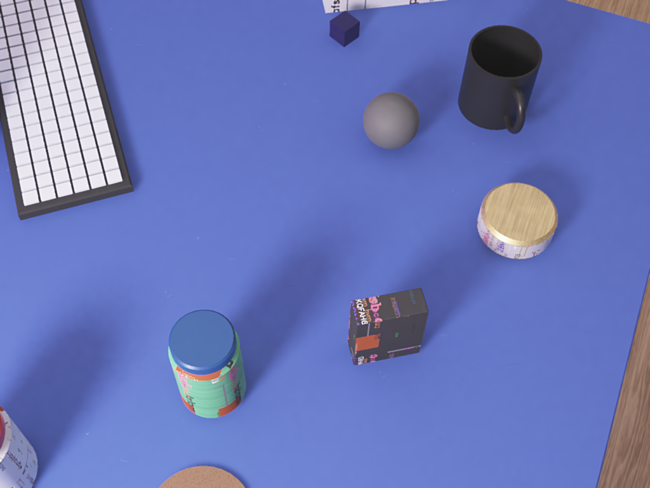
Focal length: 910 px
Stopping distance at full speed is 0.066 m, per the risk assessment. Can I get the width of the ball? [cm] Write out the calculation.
Distance ~ 104.9 cm
Edges: (363, 120), (419, 120)
Span in pixels = 419 - 363 = 56 px
Actual span = distance * span in pixels / focal length = 104.9 * 56 / 910 = 6.5 cm
